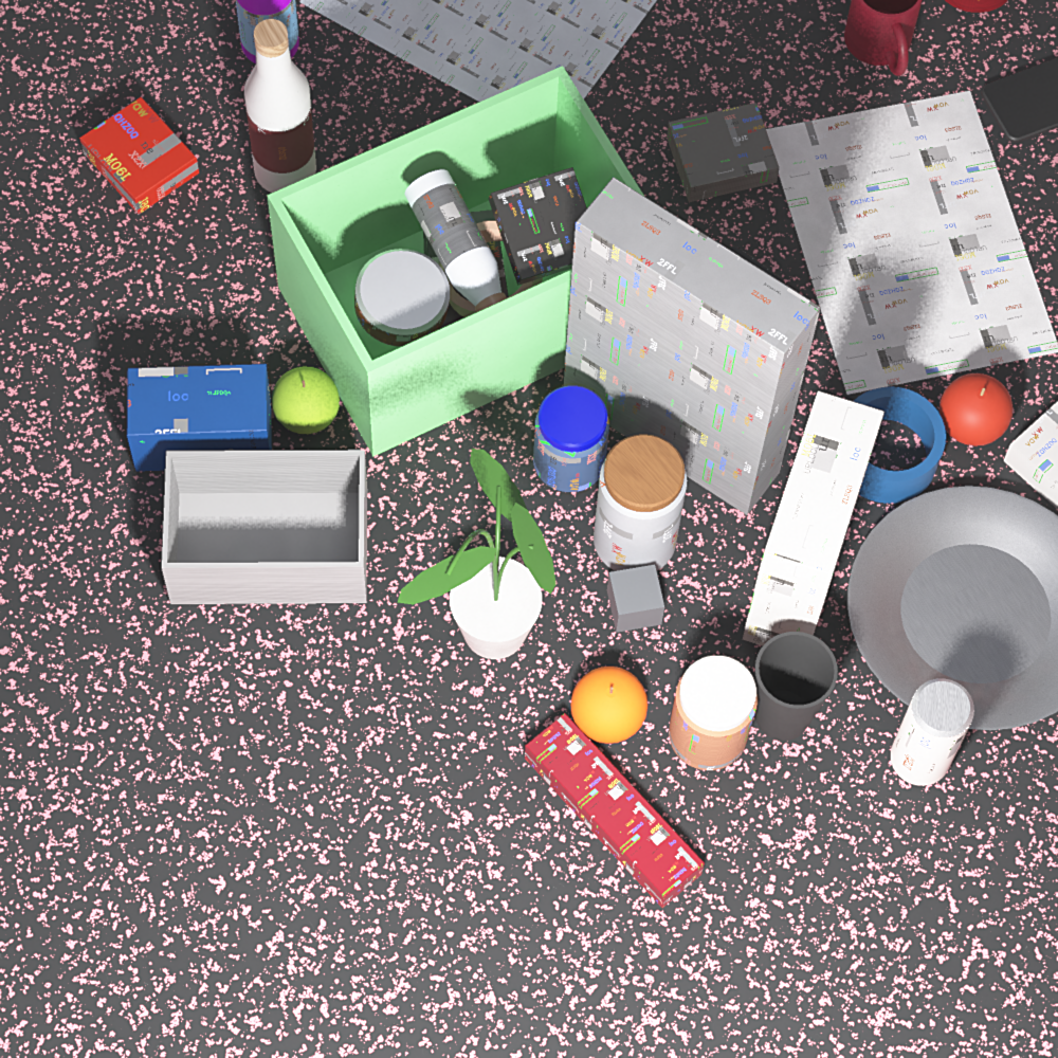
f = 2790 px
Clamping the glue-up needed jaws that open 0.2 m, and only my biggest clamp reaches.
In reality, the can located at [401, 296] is 0.08 m wide.
